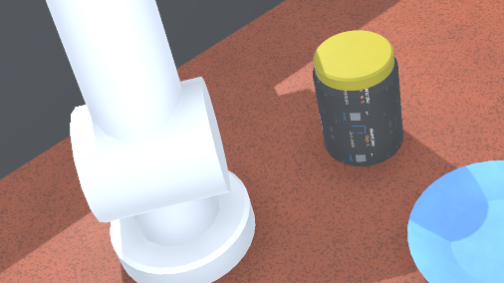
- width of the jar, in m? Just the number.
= 0.077
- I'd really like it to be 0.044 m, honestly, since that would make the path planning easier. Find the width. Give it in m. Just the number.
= 0.077
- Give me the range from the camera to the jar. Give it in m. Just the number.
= 0.684
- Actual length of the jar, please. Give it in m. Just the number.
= 0.131
